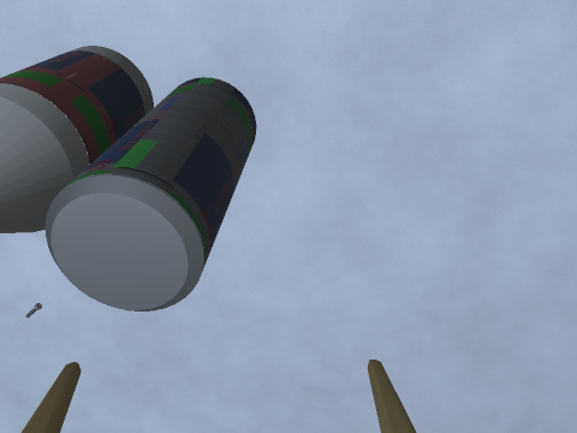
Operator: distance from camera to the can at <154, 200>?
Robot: The distance from the camera to the can at <154, 200> is 5.6 inches.
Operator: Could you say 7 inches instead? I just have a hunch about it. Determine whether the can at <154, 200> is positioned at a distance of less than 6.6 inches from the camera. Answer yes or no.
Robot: Yes
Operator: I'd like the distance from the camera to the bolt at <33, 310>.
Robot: The bolt at <33, 310> is at a depth of 13.5 inches.
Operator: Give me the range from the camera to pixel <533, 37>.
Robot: The depth at pixel <533, 37> is 9.2 inches.
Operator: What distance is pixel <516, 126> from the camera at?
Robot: In camera coordinates, pixel <516, 126> has a depth of 10.1 inches.
